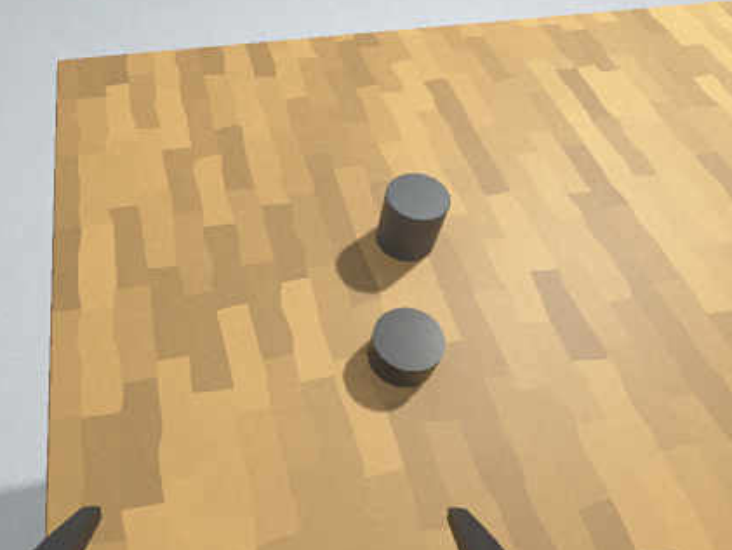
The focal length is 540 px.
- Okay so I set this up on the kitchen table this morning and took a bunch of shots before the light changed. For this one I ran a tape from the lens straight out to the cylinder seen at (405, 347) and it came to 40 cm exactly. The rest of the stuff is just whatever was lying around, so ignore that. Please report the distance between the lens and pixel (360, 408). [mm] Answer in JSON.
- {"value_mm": 397}
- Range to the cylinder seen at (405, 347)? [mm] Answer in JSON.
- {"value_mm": 400}
